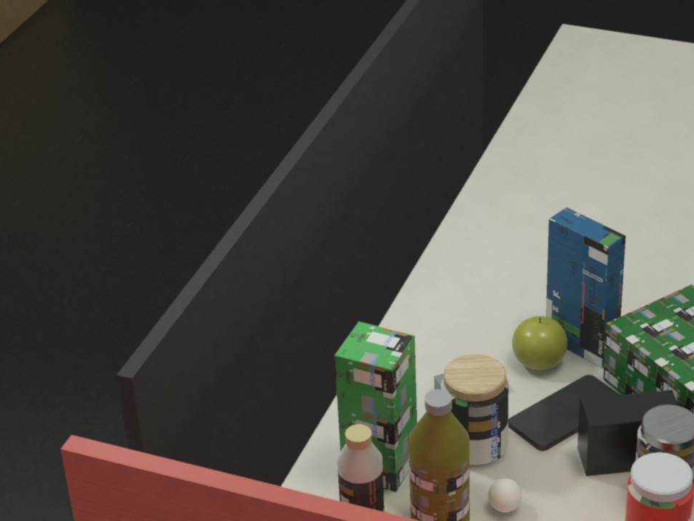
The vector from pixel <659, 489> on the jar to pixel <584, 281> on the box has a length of 0.4 m.
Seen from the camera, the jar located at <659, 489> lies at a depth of 1.9 m.
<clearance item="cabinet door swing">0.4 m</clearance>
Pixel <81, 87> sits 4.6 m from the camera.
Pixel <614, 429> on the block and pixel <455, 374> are 0.2 m apart.
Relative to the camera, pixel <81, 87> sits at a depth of 4.6 m.
